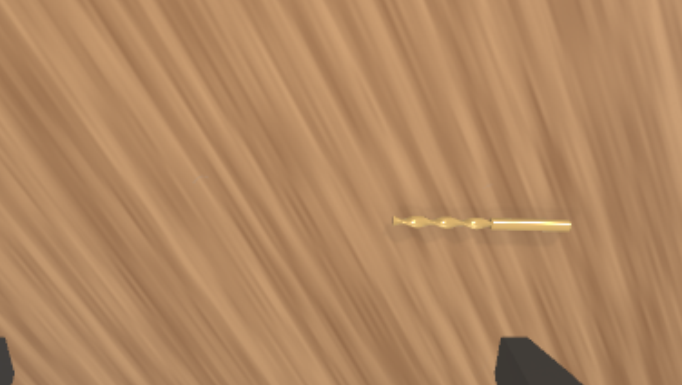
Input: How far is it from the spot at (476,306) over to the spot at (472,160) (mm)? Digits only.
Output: 47
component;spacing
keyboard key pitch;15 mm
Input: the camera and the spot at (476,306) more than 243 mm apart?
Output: no
